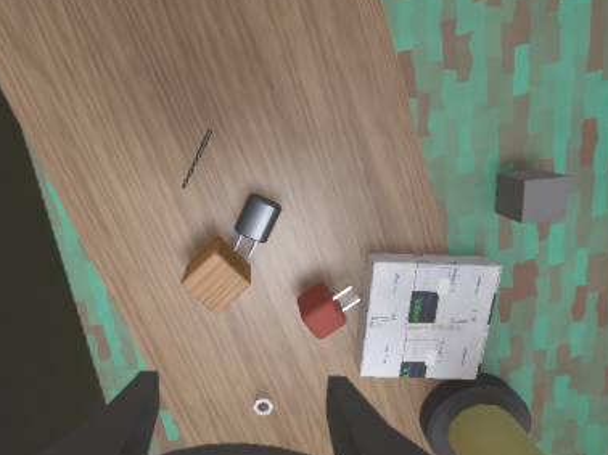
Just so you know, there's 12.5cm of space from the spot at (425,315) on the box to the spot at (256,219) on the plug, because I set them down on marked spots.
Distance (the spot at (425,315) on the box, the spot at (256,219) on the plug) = 12.5cm
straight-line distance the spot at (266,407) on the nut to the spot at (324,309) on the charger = 10.3cm
